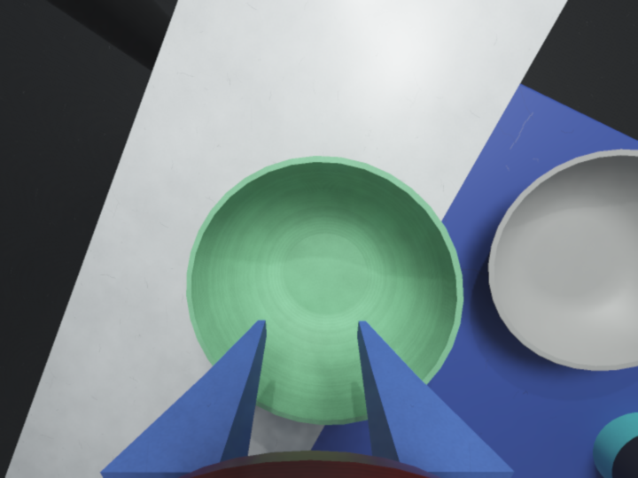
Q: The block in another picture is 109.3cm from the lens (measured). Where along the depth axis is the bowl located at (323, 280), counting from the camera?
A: Roughly 20.4cm.
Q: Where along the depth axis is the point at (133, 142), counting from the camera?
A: Roughly 20.9cm.
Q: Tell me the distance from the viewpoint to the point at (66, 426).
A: Roughly 24.6cm.
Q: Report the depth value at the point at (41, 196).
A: Roughly 106.4cm.
